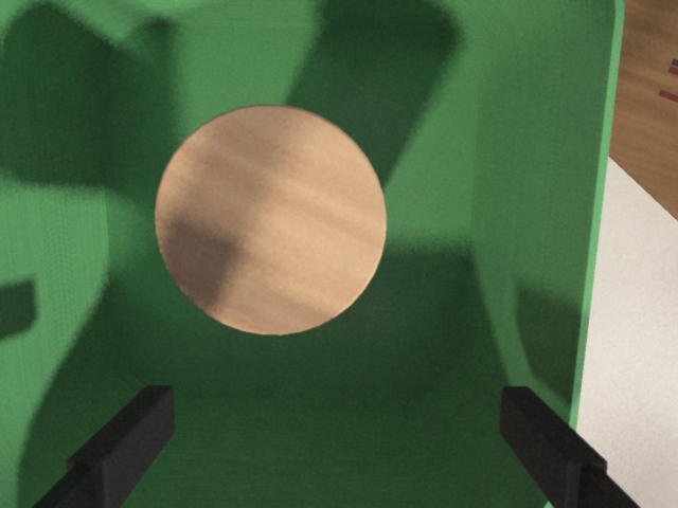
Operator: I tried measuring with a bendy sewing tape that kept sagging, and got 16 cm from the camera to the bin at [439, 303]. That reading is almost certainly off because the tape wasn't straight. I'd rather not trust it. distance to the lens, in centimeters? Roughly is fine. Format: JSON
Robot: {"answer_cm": 18}
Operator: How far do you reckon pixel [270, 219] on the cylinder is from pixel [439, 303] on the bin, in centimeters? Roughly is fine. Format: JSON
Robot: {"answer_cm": 11}
